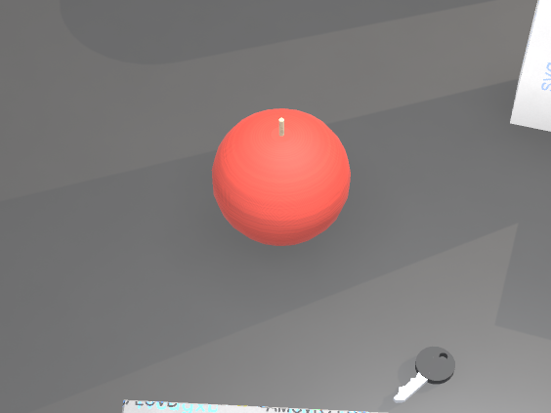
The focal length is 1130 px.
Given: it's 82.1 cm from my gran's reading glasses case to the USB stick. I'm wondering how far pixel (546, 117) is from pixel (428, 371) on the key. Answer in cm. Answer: 17.2 cm
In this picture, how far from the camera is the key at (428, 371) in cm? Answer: 52.6 cm
